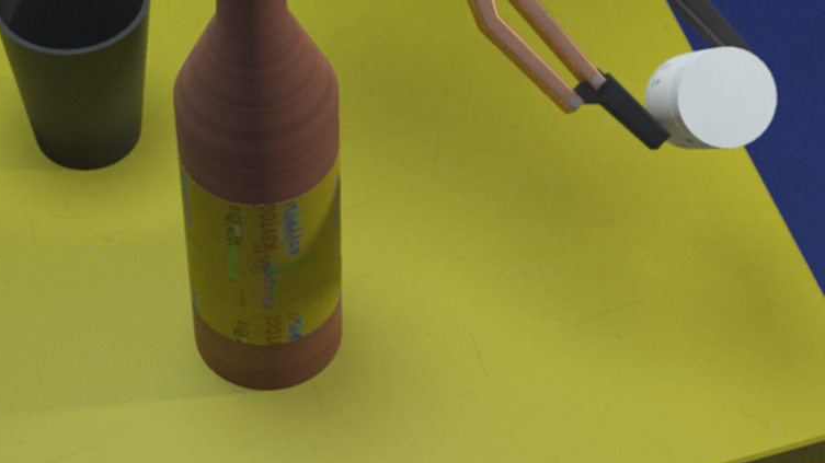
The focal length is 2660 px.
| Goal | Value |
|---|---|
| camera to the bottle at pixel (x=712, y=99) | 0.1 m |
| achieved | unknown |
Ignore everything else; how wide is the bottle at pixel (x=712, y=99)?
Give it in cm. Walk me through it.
Depth ≈ 121.1 cm
Edges: (702, 50), (718, 148)
Size in pixels = √((718 - 702)² + (148 - 50)²) = 99 px
Physical size = depth · size in pixels / focal length = 121.1 · 99 / 2660 = 4.5 cm
